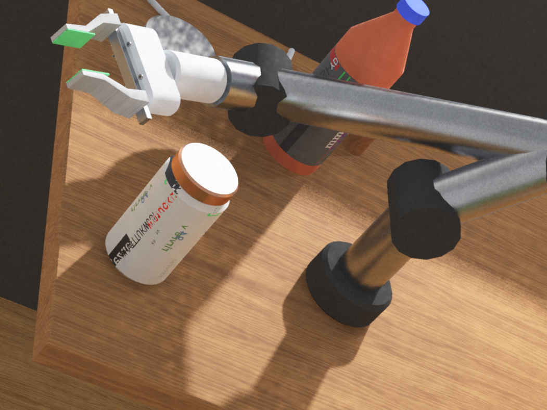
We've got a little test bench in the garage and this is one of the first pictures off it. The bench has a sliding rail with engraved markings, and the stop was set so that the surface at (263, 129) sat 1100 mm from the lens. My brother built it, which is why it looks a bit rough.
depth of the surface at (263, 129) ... 1100 mm
